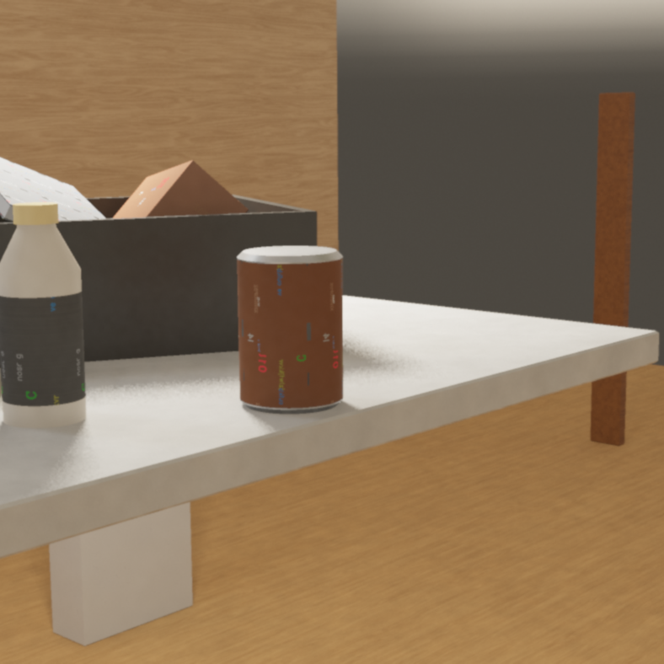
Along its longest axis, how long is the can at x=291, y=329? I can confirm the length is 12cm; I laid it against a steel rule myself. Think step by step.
True size = 12.0 cm, as given
Answer: 12.0 cm
